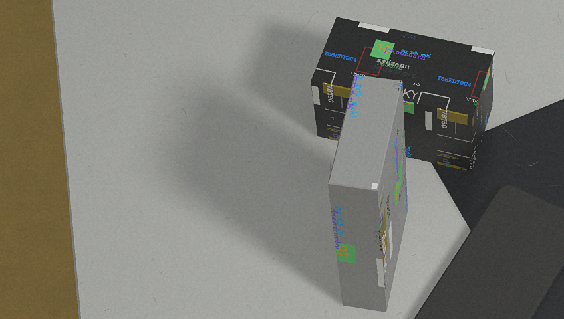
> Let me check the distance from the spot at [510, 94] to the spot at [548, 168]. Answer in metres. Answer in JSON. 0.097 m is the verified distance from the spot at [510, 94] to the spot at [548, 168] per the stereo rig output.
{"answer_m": 0.097}
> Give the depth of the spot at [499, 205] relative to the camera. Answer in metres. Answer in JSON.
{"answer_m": 1.467}
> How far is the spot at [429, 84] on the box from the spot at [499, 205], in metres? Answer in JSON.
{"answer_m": 0.134}
